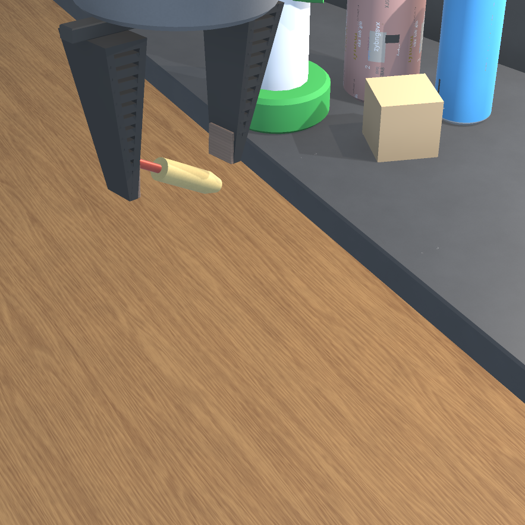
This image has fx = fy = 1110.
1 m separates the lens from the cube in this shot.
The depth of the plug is 0.52 m.
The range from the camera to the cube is 1 m.
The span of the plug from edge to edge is 0.011 m.
